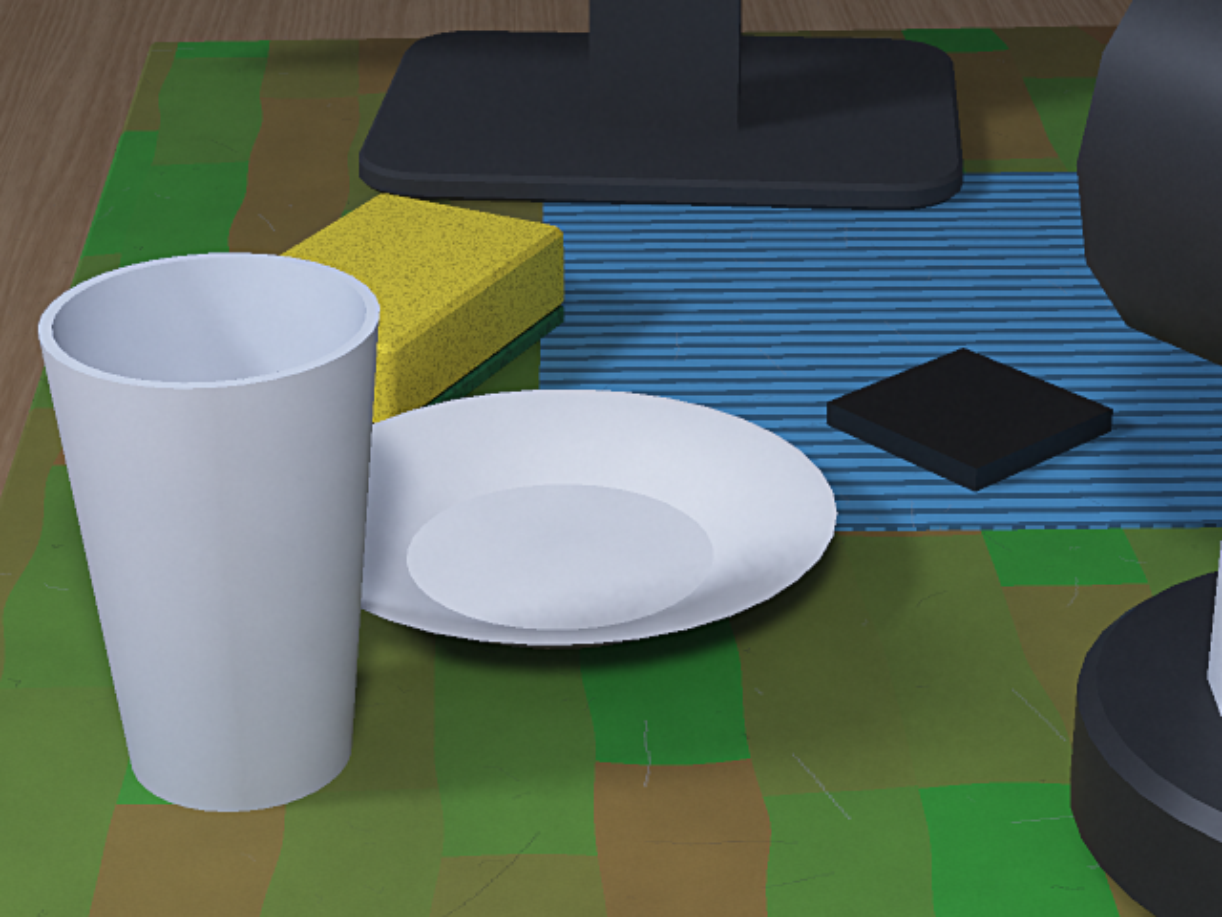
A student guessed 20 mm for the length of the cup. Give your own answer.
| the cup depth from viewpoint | 616 mm. |
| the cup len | 129 mm. |
